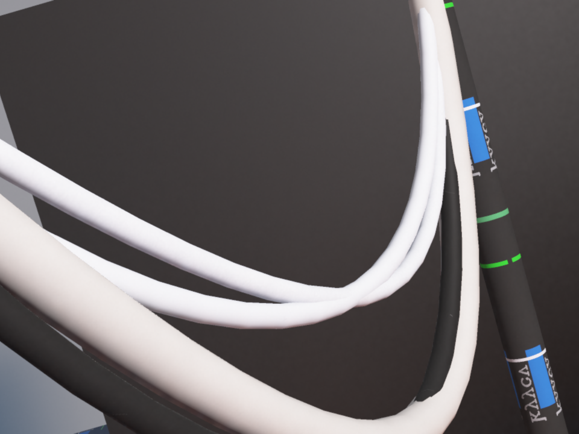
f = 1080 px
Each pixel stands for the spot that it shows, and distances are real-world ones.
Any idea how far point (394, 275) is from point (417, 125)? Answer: About 52.6 cm.
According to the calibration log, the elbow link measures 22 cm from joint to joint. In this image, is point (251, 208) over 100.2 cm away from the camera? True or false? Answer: False.
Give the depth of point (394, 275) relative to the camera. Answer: About 32.2 cm.
